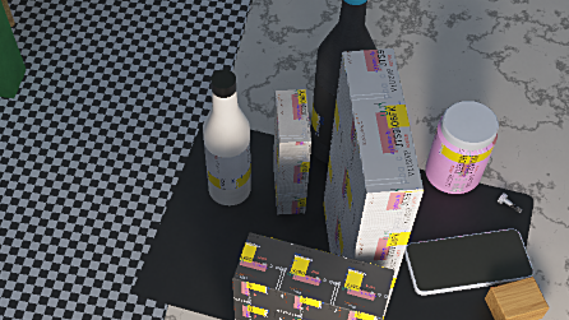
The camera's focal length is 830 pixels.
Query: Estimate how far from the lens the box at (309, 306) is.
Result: I'd say 88.7 cm.
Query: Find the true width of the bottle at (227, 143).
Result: 5.6 cm
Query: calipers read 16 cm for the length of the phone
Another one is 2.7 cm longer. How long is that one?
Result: Going by the figure you gave, it's 18.7 cm.
